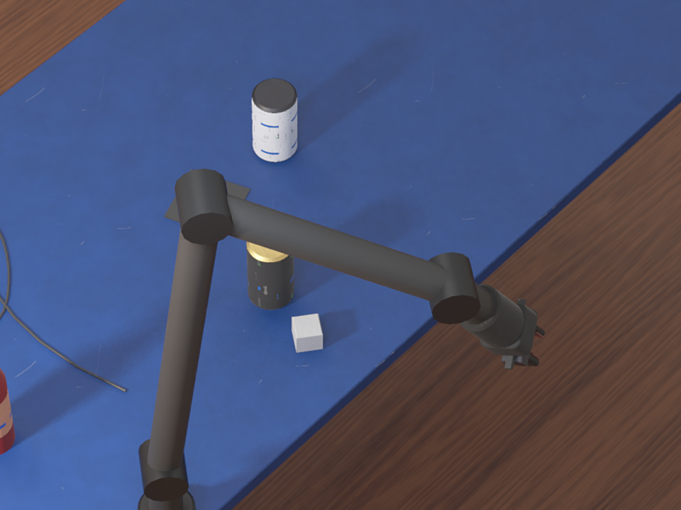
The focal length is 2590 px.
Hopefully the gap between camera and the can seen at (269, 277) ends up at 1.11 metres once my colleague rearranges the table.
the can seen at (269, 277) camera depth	3.62 metres
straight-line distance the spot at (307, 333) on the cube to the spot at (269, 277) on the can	0.09 metres
